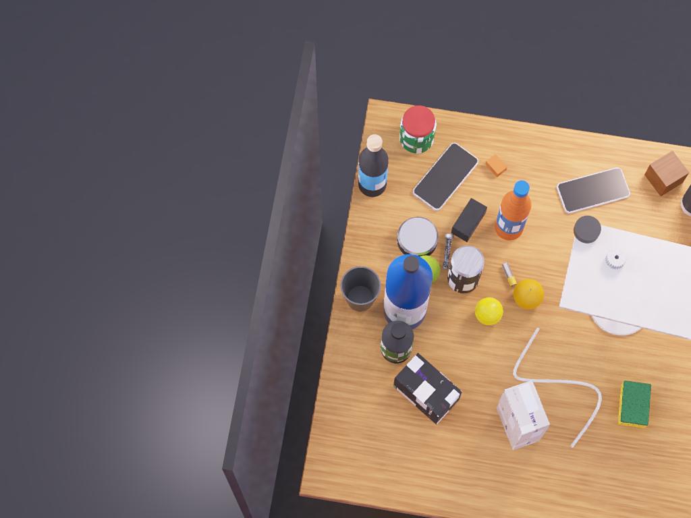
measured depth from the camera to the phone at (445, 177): 3.06 meters
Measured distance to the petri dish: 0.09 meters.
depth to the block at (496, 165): 3.06 meters
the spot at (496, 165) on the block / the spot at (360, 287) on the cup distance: 0.39 meters
